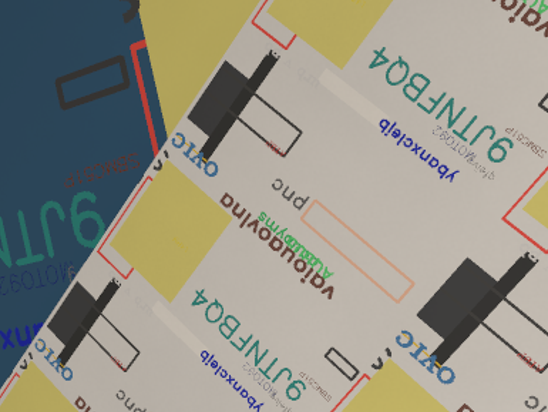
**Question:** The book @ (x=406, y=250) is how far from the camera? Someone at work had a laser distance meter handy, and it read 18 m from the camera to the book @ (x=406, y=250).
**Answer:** About 17.8 cm, going by the photo. Is 18 m a typo?

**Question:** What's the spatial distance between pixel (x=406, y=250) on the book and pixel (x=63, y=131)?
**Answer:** roughly 10 cm

